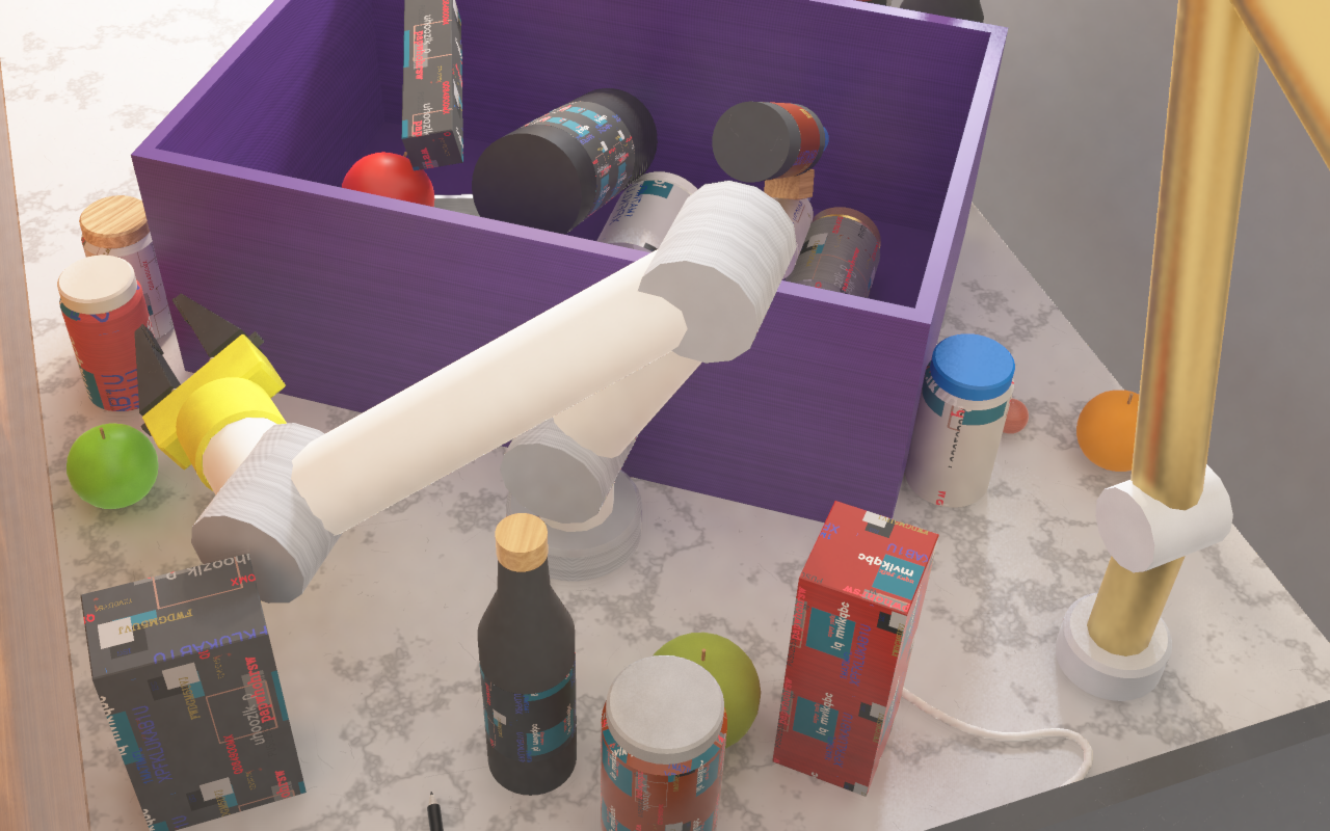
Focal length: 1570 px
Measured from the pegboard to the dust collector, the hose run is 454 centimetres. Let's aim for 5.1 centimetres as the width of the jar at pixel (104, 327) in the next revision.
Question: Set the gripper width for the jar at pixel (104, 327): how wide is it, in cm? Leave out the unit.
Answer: 6.1

